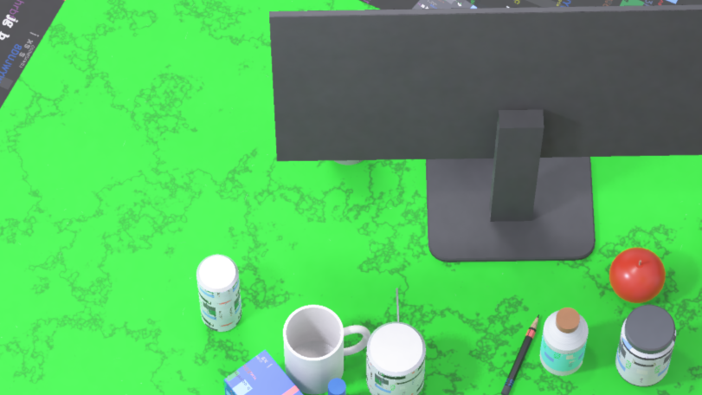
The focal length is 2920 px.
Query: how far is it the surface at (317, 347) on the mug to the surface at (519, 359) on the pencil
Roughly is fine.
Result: 26 centimetres
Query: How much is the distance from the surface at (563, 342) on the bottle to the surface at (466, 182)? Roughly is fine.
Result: 30 centimetres
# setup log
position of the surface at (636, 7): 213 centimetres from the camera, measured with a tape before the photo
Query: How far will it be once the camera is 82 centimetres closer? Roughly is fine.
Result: 131 centimetres
